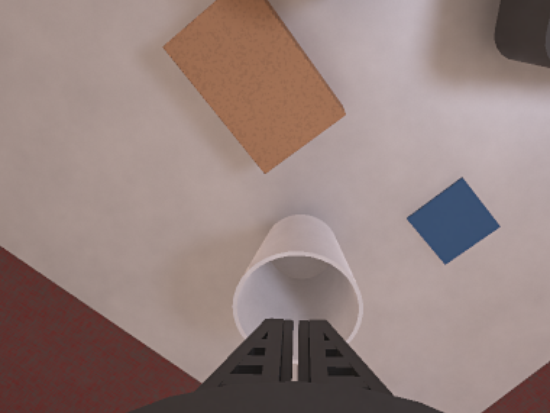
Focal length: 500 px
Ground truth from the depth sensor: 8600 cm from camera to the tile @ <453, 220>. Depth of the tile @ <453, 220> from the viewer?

8600 cm can't be right. It looks like about 41.2 cm.

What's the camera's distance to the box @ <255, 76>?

The box @ <255, 76> sits about 34.6 cm away.

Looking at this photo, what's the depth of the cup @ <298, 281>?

43.7 cm from the camera.

